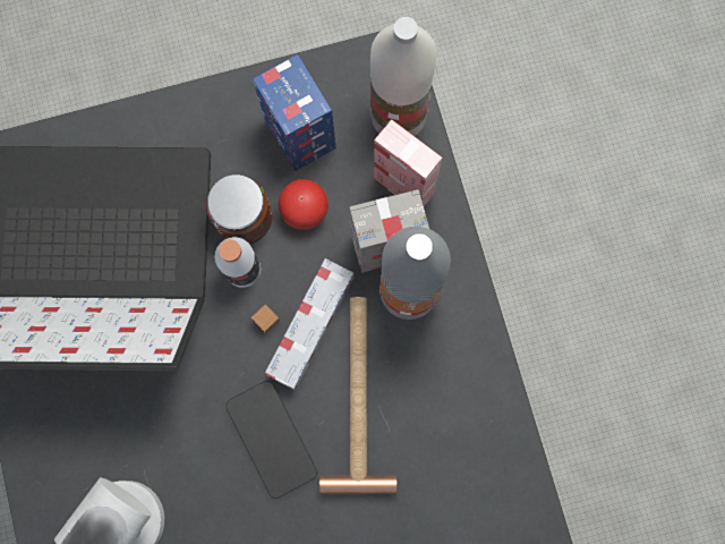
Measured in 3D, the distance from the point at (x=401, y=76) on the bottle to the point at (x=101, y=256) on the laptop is 0.54m.
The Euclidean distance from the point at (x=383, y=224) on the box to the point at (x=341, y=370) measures 0.26m.
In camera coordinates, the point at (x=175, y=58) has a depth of 2.32m.
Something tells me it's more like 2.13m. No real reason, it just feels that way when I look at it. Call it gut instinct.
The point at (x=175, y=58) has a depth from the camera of 2.32m.
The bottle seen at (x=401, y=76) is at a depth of 1.29m.
